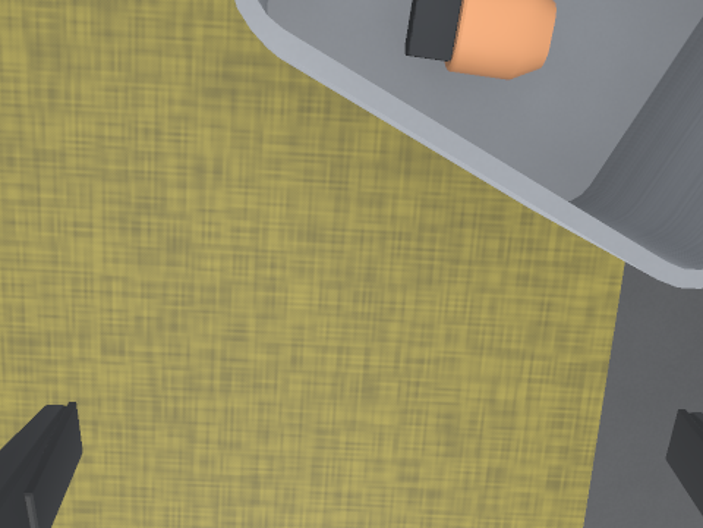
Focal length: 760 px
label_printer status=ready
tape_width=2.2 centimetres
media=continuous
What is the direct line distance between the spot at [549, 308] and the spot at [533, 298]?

0.5 centimetres

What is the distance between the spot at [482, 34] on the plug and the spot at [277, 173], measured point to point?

5.5 centimetres

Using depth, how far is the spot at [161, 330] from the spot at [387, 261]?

5.8 centimetres

